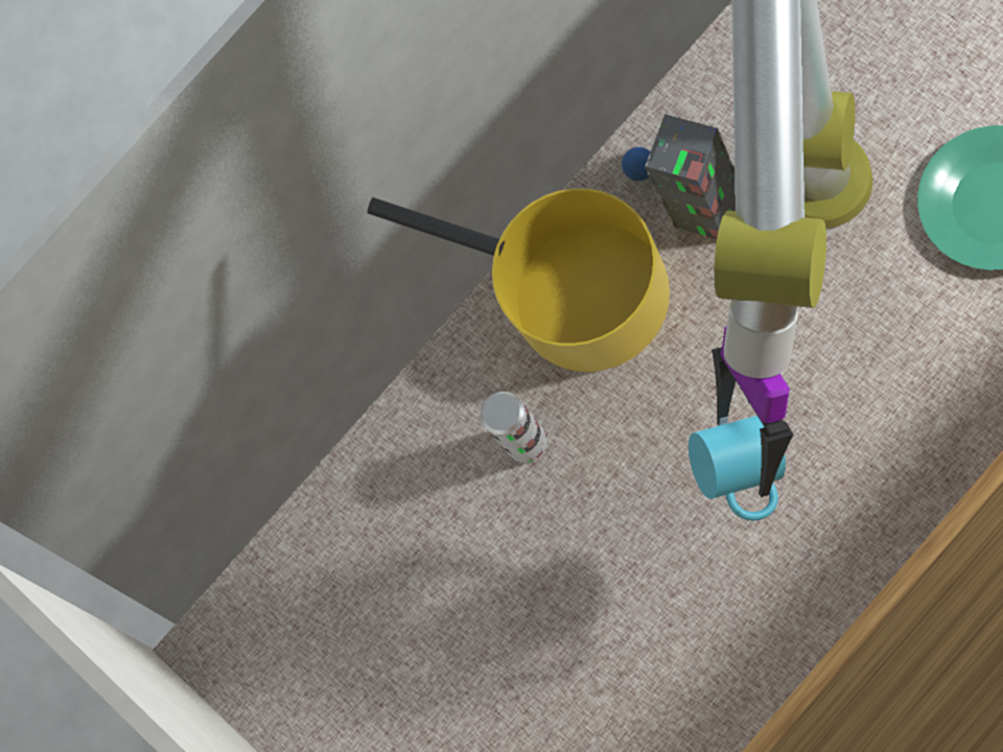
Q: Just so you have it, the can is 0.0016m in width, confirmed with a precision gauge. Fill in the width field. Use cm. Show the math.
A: 0.0016m can't be right, so I'll go by the picture.
Distance from the camera: about 306.2 cm
Edge pixels: (497, 440), (530, 413)
Size in the image = sqrt((530 - 497)^2 + (440 - 413)^2) = 43 px
Focal length: about 2600 px
Actual size = distance from the camera * size in the image / focal length = 306.2 * 43 / 2600 = 5.1 cm
